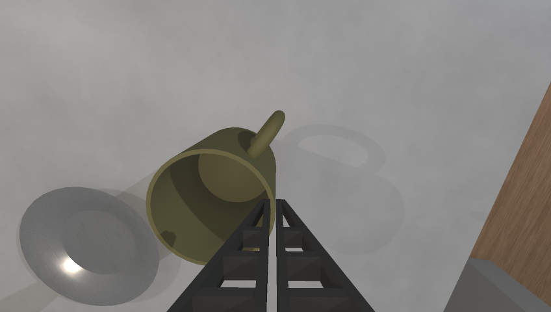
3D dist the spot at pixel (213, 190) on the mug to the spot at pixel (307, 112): 13.3 cm
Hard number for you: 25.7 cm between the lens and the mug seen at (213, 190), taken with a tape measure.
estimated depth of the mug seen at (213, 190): 25.7 cm
